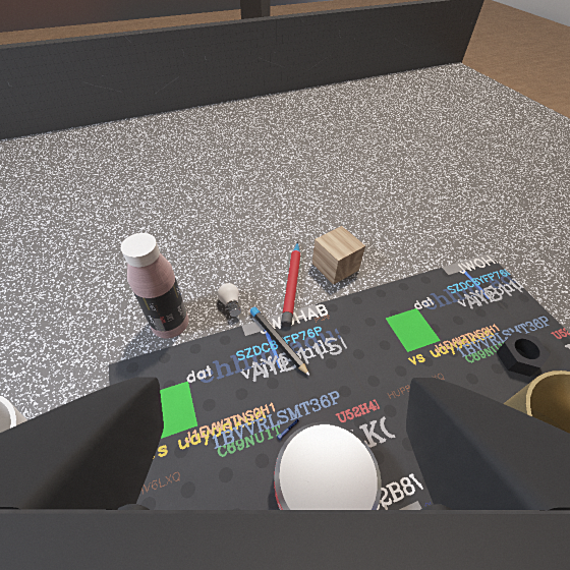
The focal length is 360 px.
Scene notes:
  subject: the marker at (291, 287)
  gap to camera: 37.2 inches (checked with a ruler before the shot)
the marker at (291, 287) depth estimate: 37.2 inches.
